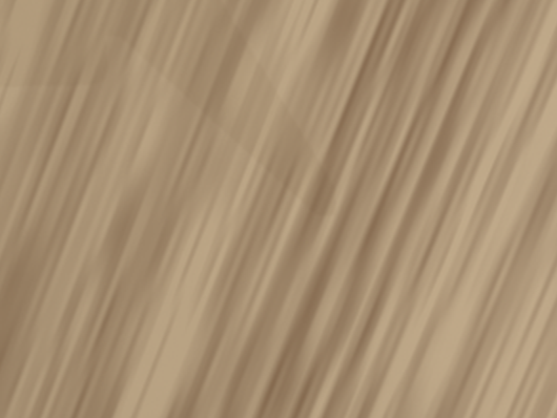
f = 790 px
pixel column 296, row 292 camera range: 24.6 cm.
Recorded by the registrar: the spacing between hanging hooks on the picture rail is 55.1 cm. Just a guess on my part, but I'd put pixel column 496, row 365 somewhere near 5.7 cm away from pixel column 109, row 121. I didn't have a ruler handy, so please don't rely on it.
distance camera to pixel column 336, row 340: 24.5 cm.
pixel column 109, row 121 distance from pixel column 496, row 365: 14.1 cm.
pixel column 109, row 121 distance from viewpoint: 25.3 cm.
